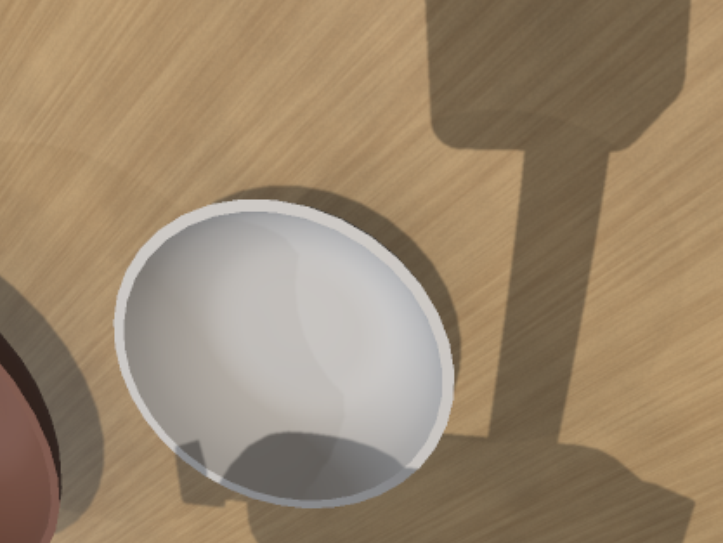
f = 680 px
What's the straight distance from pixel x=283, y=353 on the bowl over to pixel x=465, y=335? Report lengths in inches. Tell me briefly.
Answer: Around 2.2 inches.
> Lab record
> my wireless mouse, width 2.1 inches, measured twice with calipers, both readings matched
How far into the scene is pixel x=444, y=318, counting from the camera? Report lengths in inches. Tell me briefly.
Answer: About 7.7 inches.
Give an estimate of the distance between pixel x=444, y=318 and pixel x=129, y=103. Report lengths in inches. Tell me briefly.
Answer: Somewhere around 4.2 inches.
